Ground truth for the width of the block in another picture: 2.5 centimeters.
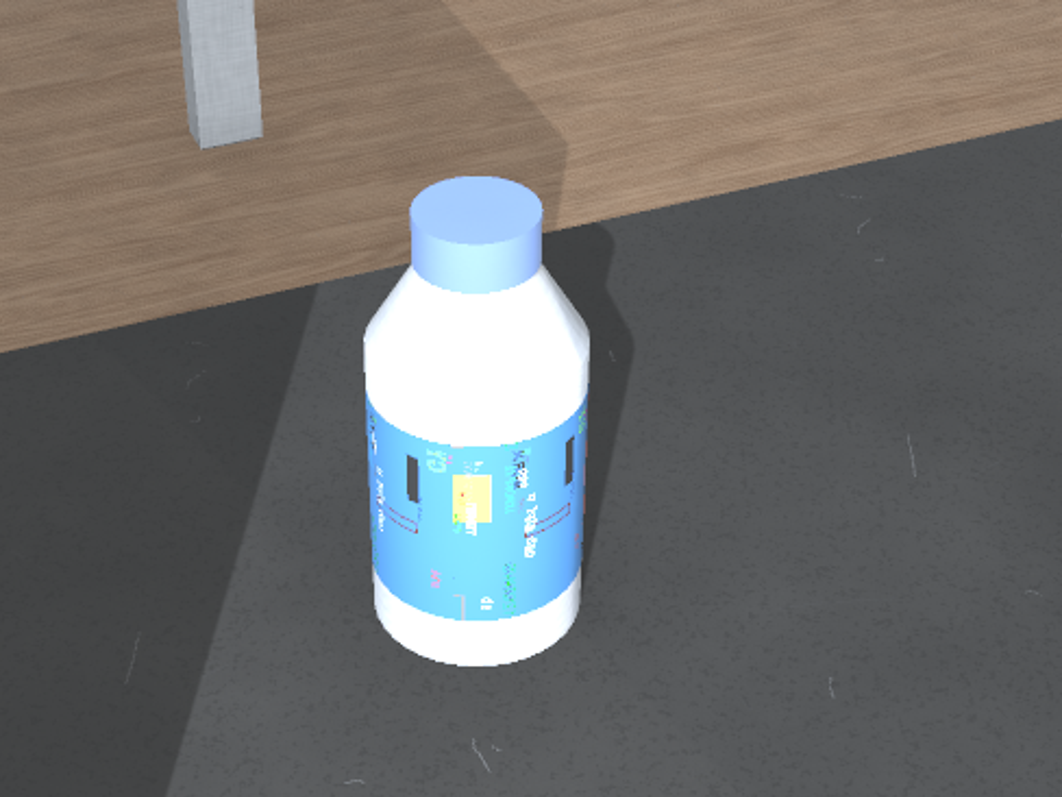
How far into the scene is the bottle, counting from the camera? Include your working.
True size ≈ 5.2 cm
Opposite edges: (366, 421), (586, 421)
Size in pixels = 586 − 366 = 220 px
Focal length ≈ 2160 px
Depth = focal length × true size ÷ size in pixels = 2160 × 5.2 ÷ 220 = 51.1 cm
